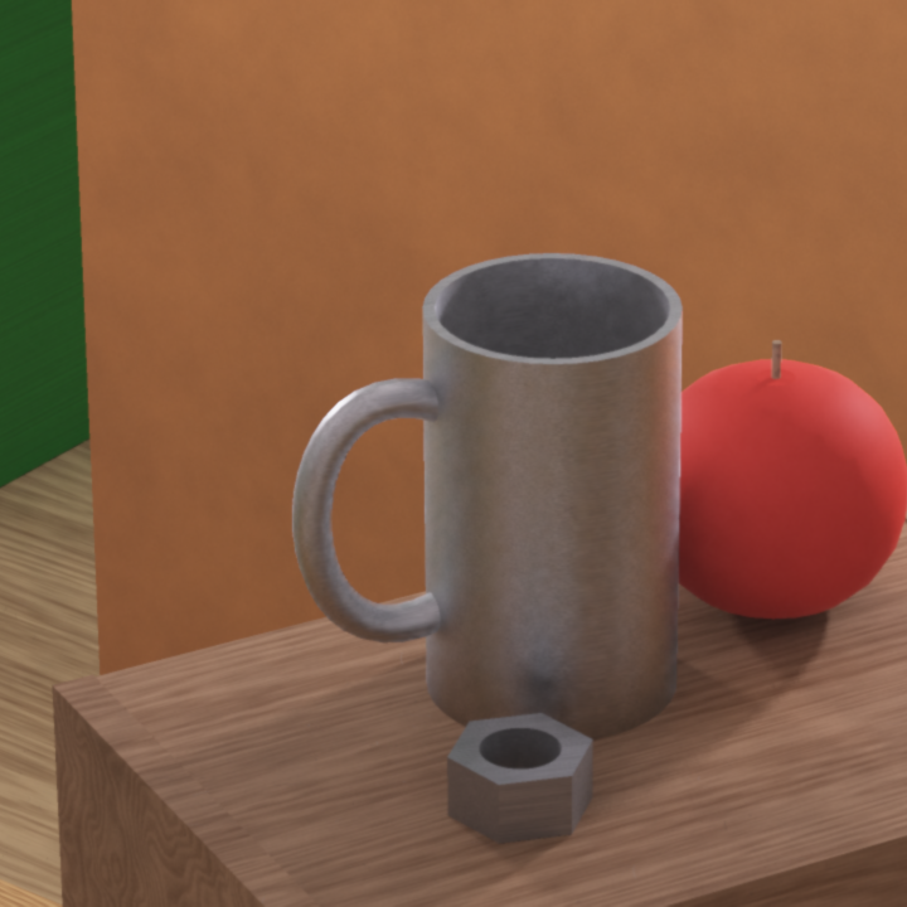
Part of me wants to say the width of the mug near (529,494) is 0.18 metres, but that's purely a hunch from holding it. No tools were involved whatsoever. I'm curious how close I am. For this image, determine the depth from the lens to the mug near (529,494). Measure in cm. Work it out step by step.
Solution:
Real span ≈ 9.8 cm
Opposite edges: (294, 492), (679, 497)
Apparent span = sqrt((679 - 294)^2 + (497 - 492)^2) = 385 px
Focal length ≈ 5330 px
Depth = focal length * real span / apparent span = 5330 * 9.8 / 385 = 135.7 cm
